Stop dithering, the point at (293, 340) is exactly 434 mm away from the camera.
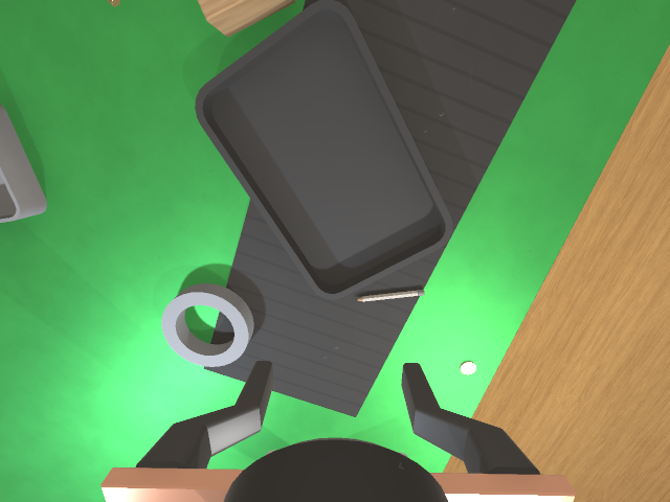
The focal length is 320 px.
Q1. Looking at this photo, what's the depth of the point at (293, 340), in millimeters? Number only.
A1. 434

